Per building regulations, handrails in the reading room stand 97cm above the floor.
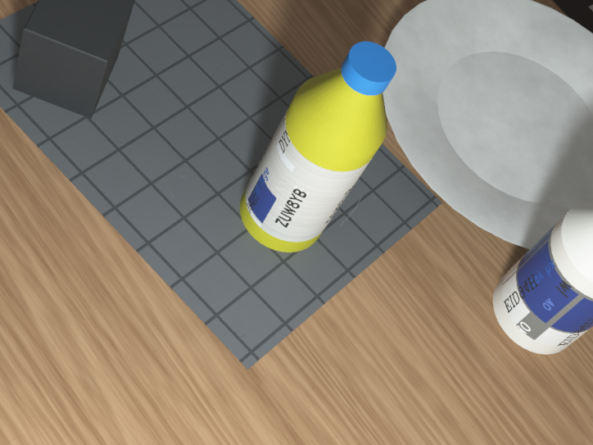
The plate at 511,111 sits 92cm from the camera.
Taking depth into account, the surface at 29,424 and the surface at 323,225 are 24cm apart.
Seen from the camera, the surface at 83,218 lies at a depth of 75cm.
